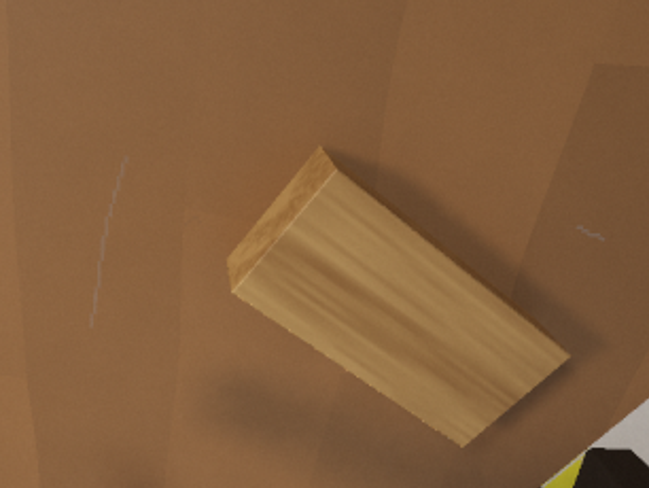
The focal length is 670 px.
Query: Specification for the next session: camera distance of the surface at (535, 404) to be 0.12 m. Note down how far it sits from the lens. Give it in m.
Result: 0.175
